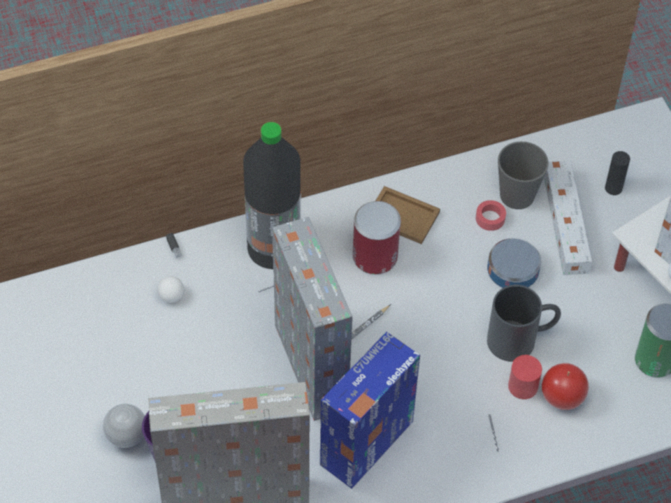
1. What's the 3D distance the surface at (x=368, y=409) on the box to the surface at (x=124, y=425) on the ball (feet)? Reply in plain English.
Going straight from the surface at (x=368, y=409) on the box to the surface at (x=124, y=425) on the ball covers 1.3 feet.
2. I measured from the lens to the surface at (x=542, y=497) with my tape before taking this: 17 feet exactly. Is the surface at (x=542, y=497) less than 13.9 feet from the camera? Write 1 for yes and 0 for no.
0
